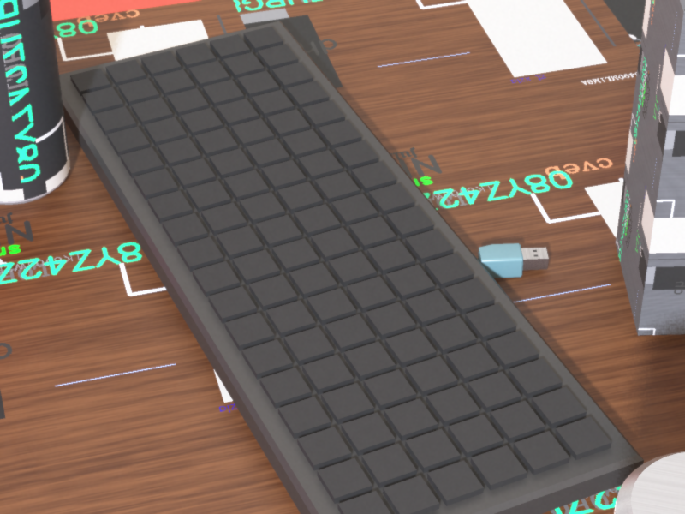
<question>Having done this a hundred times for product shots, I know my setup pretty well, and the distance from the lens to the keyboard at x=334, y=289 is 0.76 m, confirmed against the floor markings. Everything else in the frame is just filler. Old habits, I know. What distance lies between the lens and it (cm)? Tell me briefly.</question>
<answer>The depth is 76 centimetres.</answer>
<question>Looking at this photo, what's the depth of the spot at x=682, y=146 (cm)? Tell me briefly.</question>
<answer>The camera is 69.8 centimetres from the spot at x=682, y=146.</answer>
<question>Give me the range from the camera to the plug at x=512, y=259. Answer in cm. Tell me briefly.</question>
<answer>78.6 centimetres from the camera.</answer>
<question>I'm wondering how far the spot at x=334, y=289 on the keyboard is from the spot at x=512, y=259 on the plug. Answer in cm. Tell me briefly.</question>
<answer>It comes to 8.5 centimetres.</answer>
